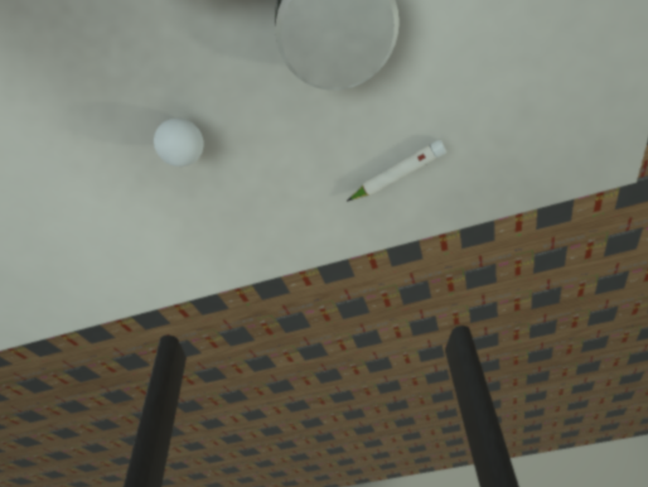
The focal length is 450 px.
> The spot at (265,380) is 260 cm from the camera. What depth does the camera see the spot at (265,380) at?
260 cm
